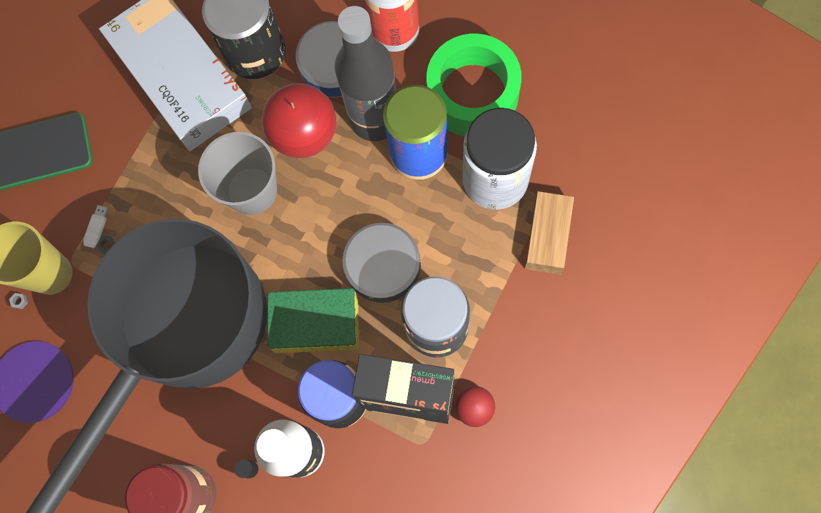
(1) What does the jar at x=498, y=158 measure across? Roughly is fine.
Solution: 7 centimetres.
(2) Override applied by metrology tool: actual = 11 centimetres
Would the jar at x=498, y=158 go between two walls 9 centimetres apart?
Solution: No.
